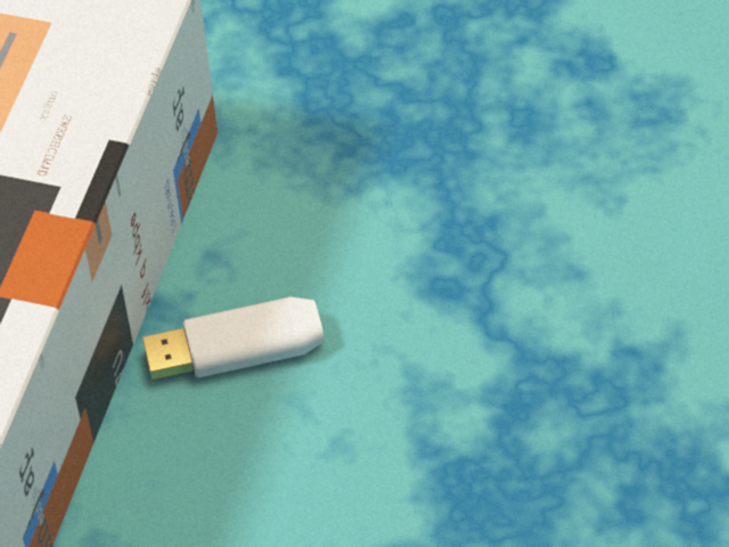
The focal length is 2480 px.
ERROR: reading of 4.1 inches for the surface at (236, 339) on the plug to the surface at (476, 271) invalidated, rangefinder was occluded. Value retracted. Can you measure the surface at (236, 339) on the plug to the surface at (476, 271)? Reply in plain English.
Just about 2.9 inches.
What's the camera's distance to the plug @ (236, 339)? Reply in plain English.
I'd say 27 inches.
